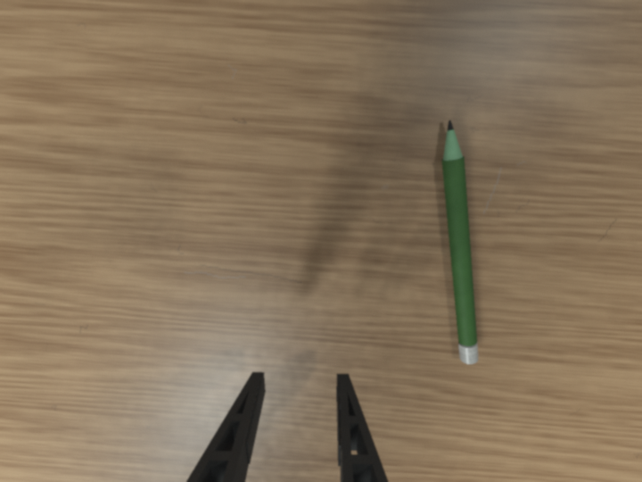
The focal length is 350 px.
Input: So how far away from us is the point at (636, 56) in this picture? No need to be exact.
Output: approx. 0.12 m
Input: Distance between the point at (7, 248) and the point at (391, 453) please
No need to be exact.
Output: approx. 0.21 m
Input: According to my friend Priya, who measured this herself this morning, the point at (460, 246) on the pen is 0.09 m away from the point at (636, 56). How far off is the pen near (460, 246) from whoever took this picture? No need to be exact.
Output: approx. 0.14 m
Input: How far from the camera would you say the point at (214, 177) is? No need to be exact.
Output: approx. 0.15 m
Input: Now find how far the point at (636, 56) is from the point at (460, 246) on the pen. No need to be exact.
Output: 0.09 m
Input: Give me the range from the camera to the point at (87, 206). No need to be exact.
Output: approx. 0.15 m
